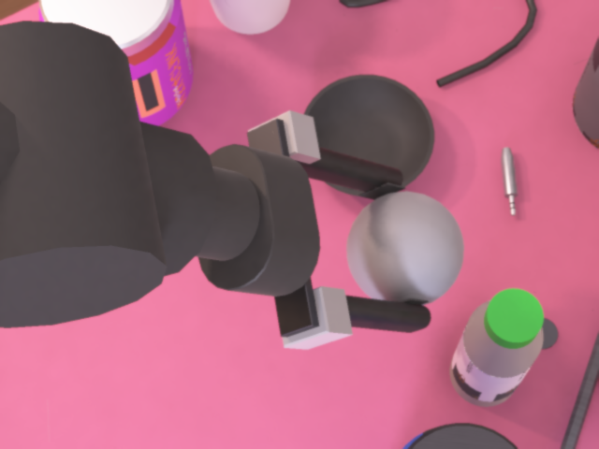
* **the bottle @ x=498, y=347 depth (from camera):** 67.9cm.
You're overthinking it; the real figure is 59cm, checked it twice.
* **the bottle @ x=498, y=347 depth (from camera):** 59cm.
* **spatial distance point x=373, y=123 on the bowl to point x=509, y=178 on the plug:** 8.4cm.
